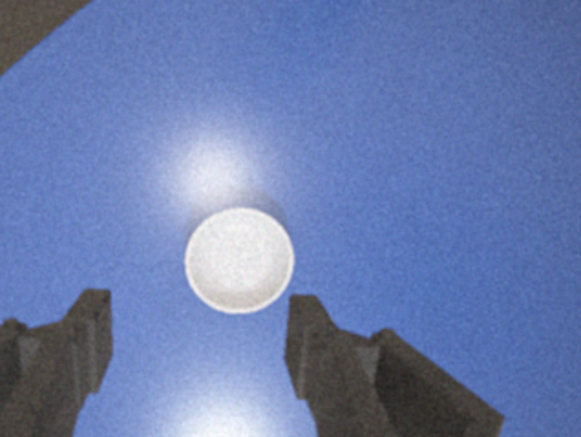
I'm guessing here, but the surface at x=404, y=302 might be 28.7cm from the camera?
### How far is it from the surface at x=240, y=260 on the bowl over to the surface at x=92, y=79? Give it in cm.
21.9

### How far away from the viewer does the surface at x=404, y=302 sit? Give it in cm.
49.1

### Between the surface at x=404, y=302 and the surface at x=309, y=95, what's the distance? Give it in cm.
23.1

